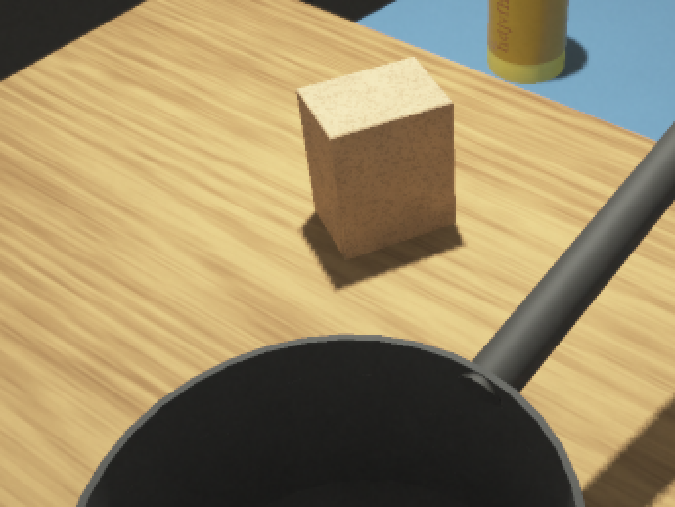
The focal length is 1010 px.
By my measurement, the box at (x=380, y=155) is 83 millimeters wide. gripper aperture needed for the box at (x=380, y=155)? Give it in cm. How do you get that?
Actual size = 8.3 cm (as stated)
Answer: 8.3 cm
